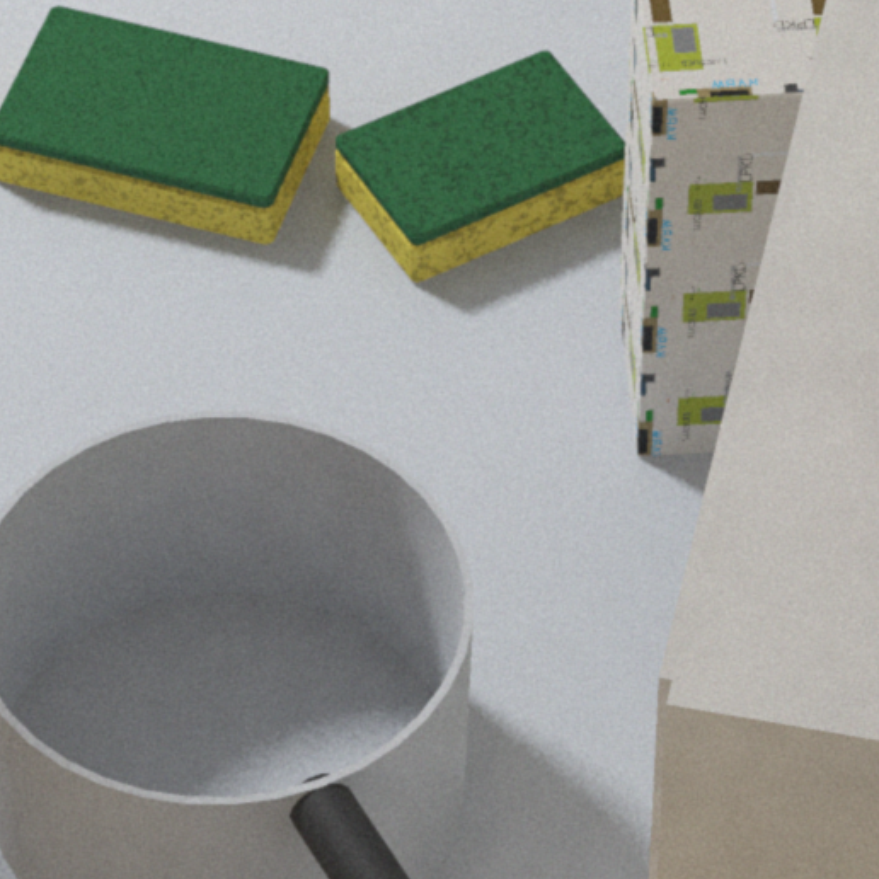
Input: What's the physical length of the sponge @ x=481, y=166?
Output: 0.1 m end to end.
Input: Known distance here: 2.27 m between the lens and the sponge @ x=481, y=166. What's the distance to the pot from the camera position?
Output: The camera is 2.14 m from the pot.
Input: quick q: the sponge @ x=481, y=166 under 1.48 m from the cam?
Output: No
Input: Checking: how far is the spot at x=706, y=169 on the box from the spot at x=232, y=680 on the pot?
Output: It comes to 0.25 m.
